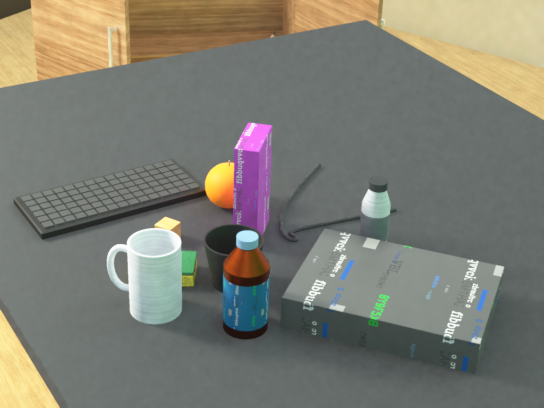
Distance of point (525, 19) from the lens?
4.58 m

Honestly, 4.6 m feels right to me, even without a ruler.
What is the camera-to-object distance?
4.58 m

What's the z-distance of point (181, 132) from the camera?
2.06 m

